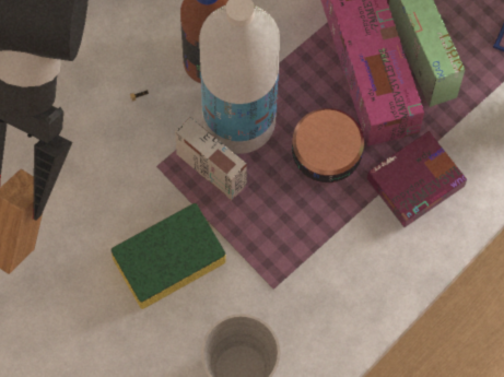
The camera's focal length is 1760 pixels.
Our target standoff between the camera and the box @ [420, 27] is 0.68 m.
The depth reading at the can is 2.09 m.
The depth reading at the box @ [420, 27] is 2.1 m.
